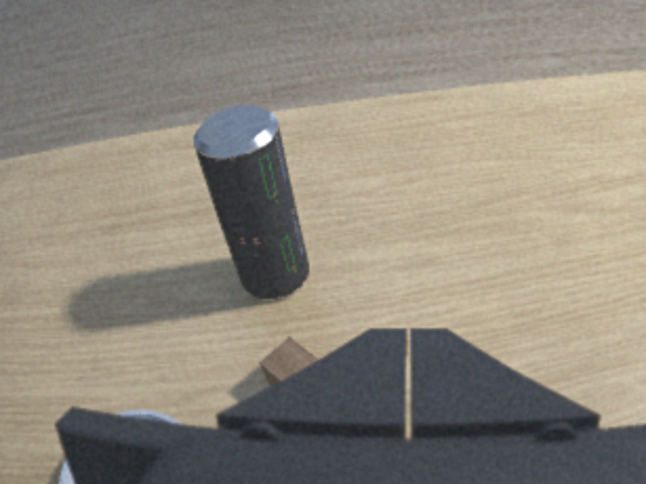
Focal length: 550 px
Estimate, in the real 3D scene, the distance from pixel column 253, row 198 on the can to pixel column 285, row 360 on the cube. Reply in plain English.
Straight line: 9.9cm.
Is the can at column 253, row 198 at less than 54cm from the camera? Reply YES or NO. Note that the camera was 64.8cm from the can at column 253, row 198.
NO
